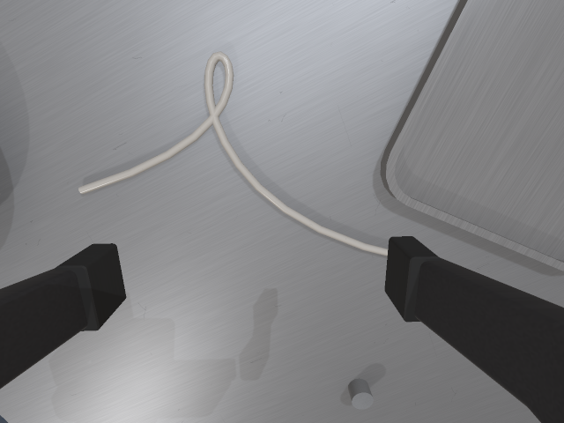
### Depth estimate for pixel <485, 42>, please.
~206 millimetres

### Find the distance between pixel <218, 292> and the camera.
~261 millimetres

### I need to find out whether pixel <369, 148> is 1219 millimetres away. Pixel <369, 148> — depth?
~228 millimetres

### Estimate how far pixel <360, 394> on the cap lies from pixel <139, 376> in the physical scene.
~211 millimetres

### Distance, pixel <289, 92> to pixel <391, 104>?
~76 millimetres

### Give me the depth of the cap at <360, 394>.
~277 millimetres

